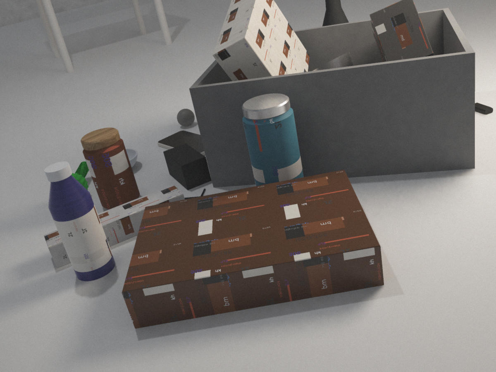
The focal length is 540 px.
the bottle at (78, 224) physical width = 0.051 m
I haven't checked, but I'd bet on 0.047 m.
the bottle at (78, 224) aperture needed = 0.051 m
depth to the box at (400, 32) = 0.815 m
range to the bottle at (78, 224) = 0.669 m
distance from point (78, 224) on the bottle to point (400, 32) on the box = 0.544 m
